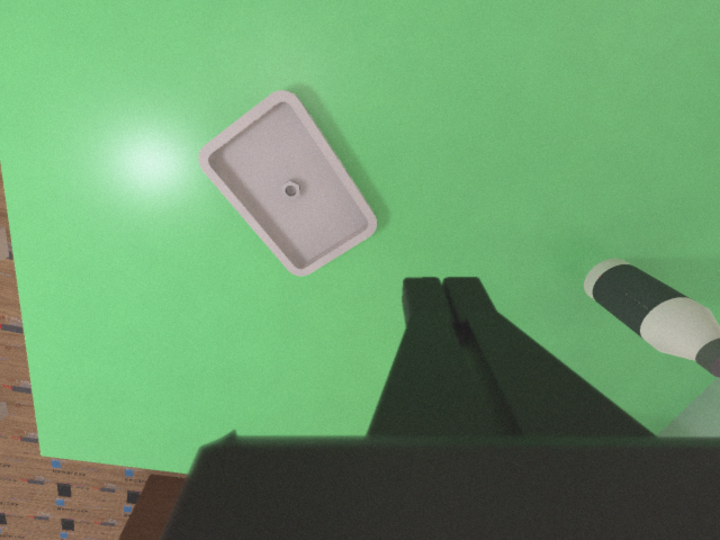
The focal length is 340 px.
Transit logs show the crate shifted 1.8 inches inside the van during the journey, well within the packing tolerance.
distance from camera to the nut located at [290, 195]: 12.5 inches
